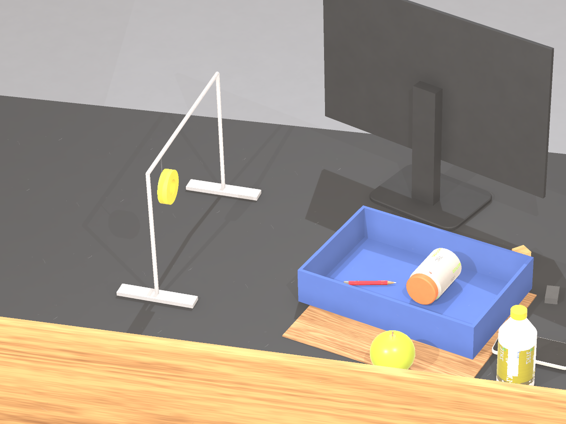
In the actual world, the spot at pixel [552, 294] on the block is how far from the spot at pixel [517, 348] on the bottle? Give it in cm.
32
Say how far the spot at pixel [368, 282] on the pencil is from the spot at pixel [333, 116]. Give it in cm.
49
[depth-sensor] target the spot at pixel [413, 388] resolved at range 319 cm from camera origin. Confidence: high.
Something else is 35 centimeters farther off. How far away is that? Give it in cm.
354
